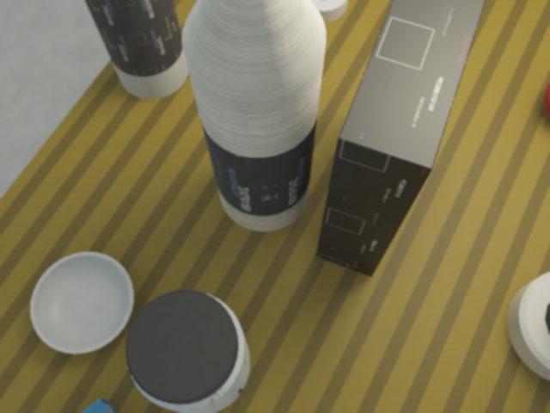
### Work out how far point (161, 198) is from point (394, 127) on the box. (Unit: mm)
297

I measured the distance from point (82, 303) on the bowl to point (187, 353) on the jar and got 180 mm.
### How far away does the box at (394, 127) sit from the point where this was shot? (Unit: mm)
343

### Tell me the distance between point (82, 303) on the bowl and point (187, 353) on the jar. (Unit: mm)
180

